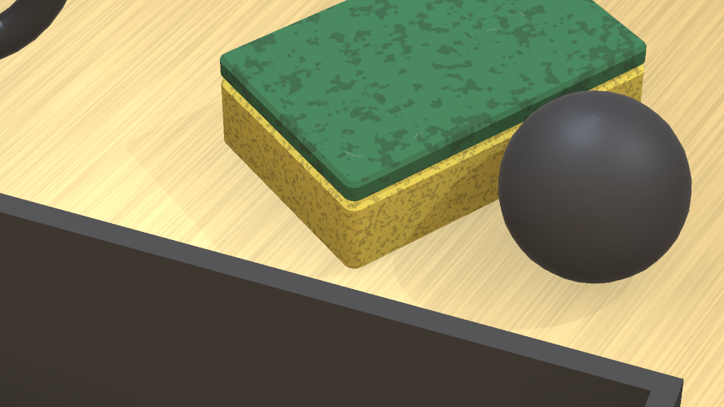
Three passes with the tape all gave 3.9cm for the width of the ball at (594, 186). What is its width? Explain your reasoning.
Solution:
True size ≈ 3.9 cm, as given
Answer: 3.9 cm
